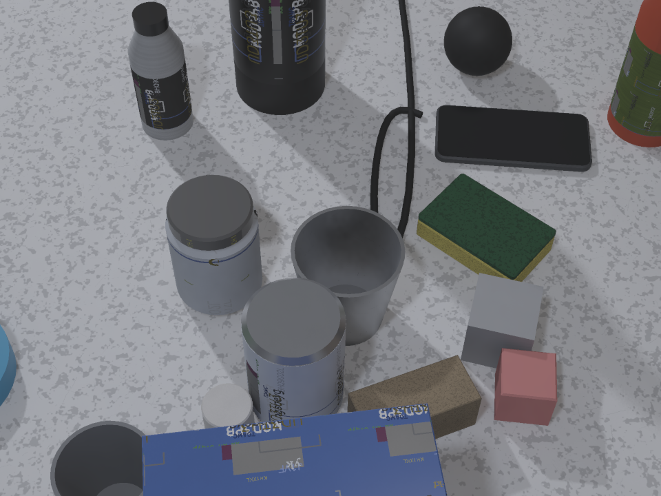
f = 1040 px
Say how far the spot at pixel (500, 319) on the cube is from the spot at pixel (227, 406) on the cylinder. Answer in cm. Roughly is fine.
22 centimetres
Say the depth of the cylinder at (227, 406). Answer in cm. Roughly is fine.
76 centimetres
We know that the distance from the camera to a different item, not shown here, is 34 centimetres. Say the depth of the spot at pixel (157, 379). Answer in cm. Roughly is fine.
82 centimetres
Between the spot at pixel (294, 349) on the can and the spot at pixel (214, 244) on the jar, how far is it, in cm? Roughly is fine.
12 centimetres
